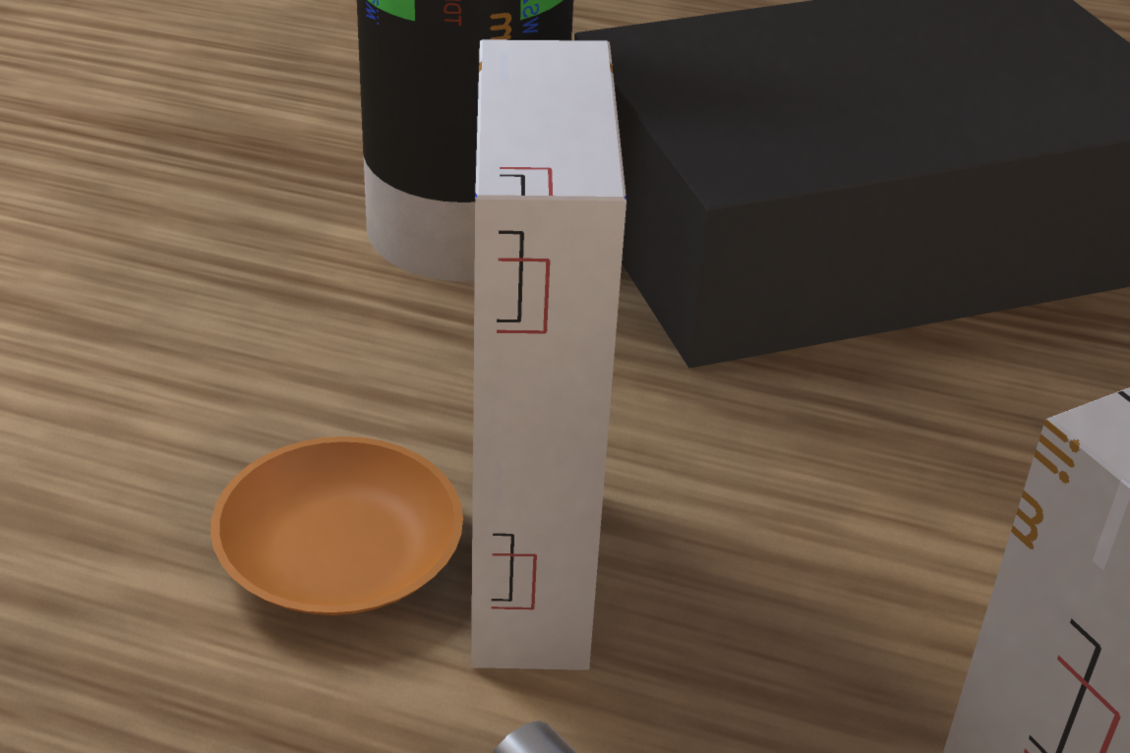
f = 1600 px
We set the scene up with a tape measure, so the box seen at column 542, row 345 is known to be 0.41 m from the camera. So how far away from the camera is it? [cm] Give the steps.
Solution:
Distance from the camera ≈ 41.0 cm (given)
So the depth is 41.0 cm.
